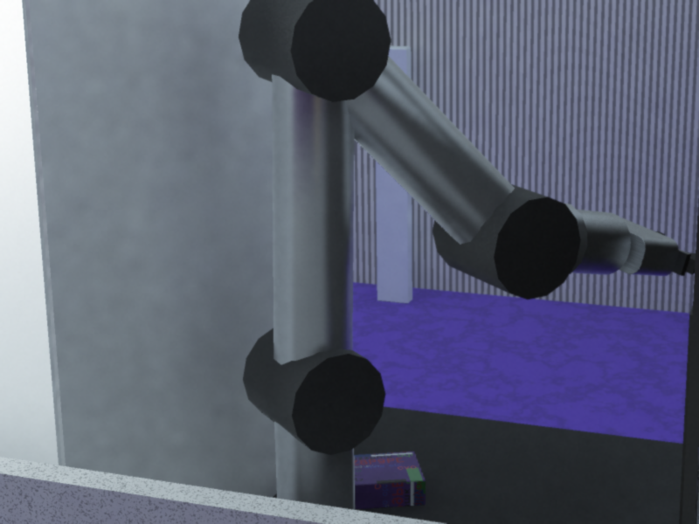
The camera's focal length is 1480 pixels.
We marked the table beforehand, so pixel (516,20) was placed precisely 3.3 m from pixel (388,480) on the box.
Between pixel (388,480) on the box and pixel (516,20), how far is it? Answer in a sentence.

It's 3.3 m, as stated.

